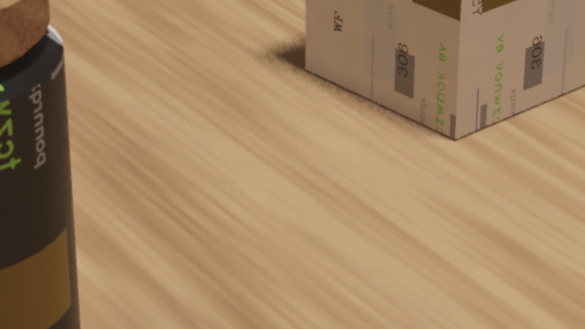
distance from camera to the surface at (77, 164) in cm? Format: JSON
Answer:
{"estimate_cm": 57.1}
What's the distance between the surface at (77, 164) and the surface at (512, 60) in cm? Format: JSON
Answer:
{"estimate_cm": 13.2}
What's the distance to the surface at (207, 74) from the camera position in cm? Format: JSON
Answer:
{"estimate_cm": 62.6}
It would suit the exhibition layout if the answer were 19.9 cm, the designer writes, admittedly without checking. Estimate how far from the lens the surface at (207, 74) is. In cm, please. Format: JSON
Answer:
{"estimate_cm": 62.6}
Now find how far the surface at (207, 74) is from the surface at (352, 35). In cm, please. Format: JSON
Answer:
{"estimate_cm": 5.1}
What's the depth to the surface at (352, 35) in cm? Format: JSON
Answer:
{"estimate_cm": 60.4}
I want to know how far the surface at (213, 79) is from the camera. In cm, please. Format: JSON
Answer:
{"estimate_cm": 62.2}
